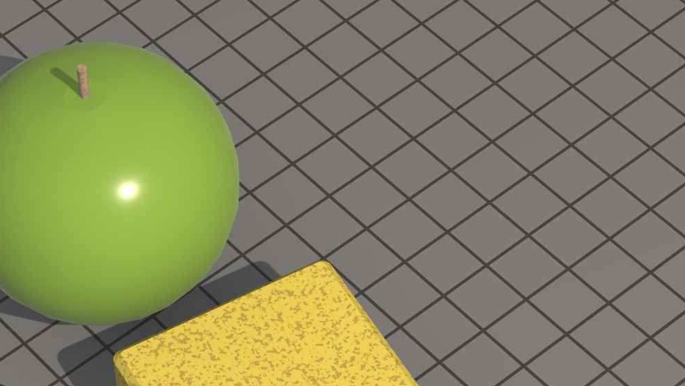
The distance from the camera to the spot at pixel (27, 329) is 0.75 m.
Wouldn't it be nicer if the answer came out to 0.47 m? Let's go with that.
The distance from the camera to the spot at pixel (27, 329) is 0.75 m.
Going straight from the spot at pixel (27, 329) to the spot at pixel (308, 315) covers 0.08 m.
